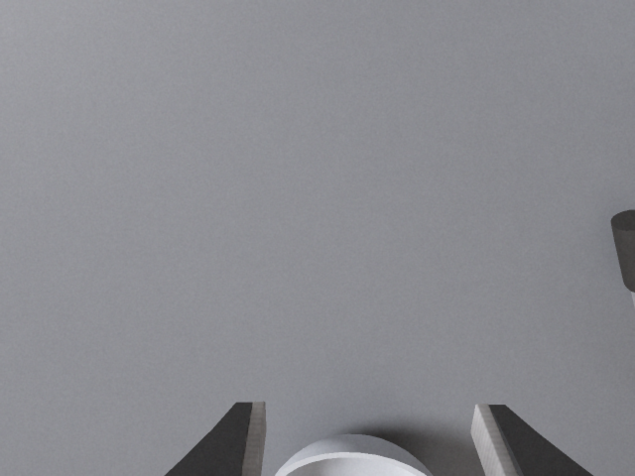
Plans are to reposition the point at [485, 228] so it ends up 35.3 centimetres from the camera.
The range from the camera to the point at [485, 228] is 17.2 centimetres.
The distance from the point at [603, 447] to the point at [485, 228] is 12.2 centimetres.
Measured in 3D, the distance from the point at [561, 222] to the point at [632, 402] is 9.1 centimetres.
